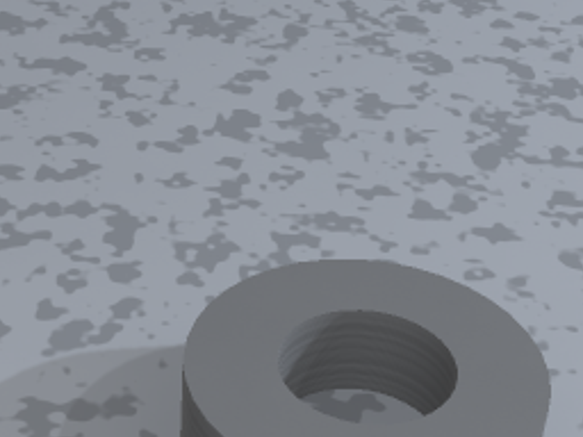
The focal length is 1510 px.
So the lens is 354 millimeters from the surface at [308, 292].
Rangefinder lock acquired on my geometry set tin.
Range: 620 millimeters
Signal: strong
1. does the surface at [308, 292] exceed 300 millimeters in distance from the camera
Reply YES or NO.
YES
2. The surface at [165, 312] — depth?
It's 383 millimeters away.
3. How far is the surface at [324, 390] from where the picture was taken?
It's 361 millimeters away.
